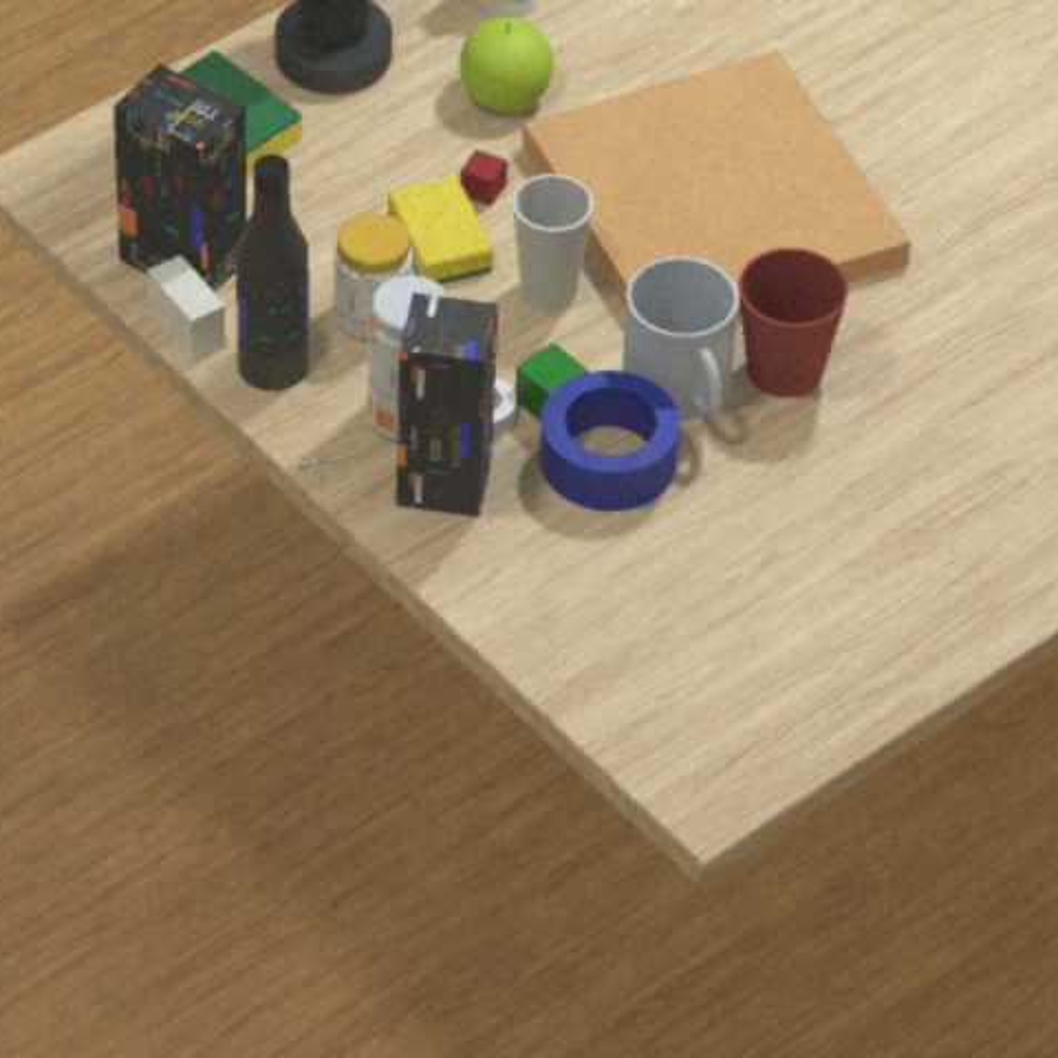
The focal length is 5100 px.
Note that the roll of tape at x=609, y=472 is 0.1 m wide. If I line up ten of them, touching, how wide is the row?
1 m
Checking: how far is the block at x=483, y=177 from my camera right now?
Roughly 3.93 m
